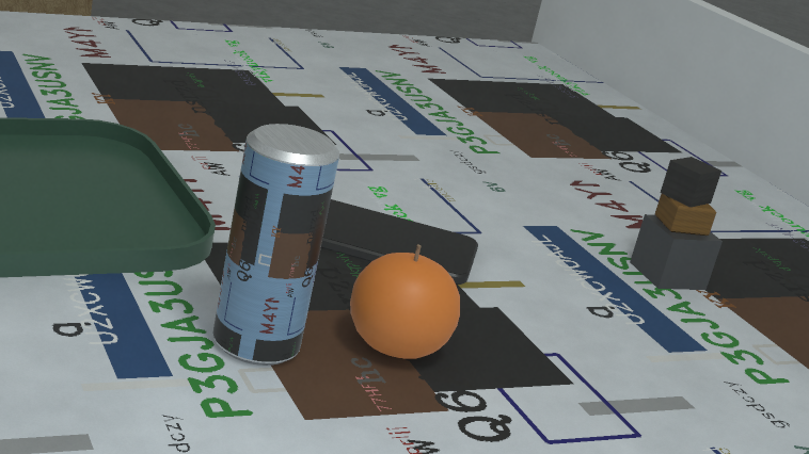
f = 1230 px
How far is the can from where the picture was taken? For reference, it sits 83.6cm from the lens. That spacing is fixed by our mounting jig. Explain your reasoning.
Distance ≈ 83.6 cm (as stated)
There's nothing to calculate: the depth is 83.6 cm.
